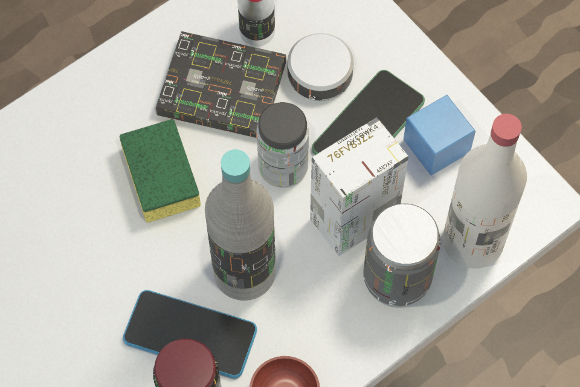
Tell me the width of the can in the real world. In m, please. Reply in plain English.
I'd say 0.08 metres.
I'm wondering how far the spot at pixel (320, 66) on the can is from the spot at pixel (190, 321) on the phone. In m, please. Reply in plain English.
approx 0.37 metres
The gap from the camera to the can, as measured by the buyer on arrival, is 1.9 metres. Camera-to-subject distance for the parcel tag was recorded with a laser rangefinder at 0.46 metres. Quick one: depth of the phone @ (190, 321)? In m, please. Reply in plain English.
1.78 metres.
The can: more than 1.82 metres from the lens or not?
yes
